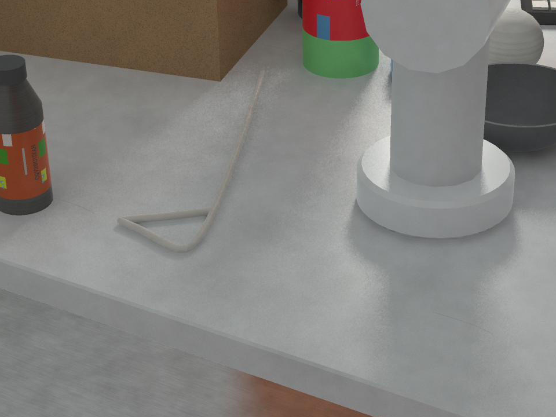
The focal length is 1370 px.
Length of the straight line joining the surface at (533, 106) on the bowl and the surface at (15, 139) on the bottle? roughly 0.475 metres
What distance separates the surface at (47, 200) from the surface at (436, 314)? Somewhere around 0.347 metres.
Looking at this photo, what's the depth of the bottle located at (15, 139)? It's 1.095 metres away.
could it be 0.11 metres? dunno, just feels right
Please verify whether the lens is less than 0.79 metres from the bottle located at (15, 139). No.
